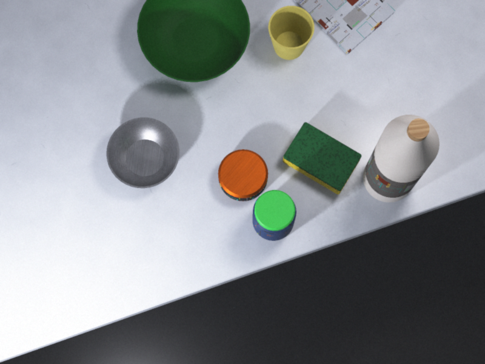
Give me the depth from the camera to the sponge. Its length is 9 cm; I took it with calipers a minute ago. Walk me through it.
Actual span ≈ 9.0 cm (given)
Opposite edges: (292, 140), (350, 175)
Apparent span = √((350 − 292)² + (175 − 140)²) = 68 px
Focal length ≈ 1000 px
Distance = focal length × actual span ÷ apparent span = 1000 × 9.0 ÷ 68 = 132.4 cm
